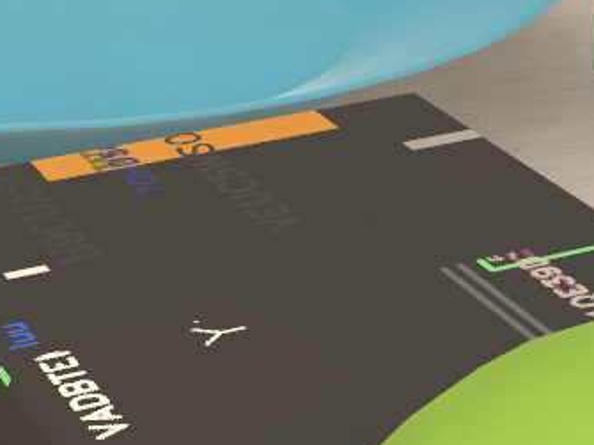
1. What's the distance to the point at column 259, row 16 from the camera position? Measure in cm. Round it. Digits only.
39
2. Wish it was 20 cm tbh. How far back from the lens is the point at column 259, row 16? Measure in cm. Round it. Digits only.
39
